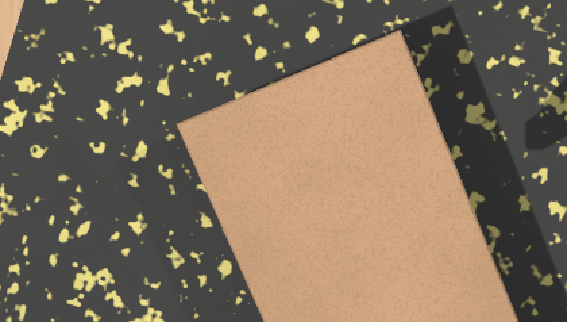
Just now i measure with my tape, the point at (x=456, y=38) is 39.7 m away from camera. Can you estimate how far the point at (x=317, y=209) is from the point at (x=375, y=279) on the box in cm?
3.5 centimeters
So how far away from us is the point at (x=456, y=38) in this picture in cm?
Roughly 39.7 centimeters. The 39.7 m figure must have the wrong number or unit.
